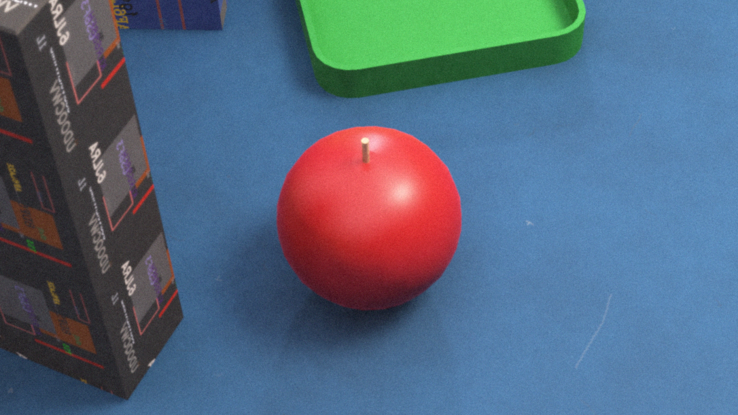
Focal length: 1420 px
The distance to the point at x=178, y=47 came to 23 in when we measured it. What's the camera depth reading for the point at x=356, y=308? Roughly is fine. Approx. 19 in
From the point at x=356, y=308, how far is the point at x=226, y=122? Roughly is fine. Approx. 5 in
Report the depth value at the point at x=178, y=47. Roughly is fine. 23 in
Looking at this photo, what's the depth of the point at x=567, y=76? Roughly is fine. Approx. 22 in
